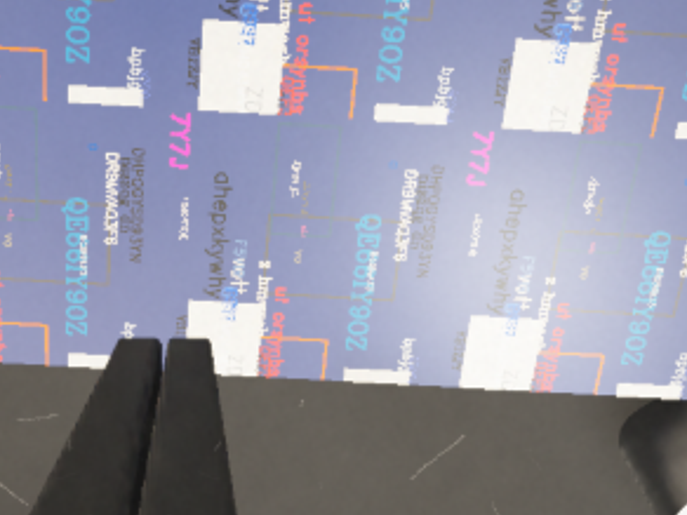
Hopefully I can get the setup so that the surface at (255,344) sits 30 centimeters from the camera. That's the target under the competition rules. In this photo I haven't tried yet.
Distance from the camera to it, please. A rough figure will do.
Approximately 26 centimeters
